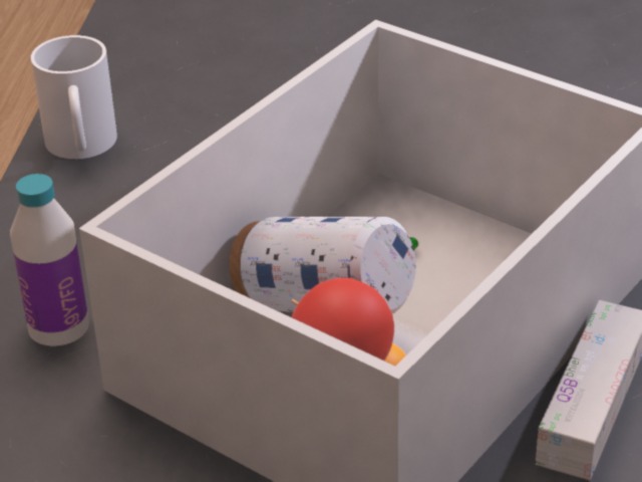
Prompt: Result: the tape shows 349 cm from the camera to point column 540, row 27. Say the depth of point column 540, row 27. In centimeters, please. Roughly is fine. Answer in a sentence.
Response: You said it's 349 cm.

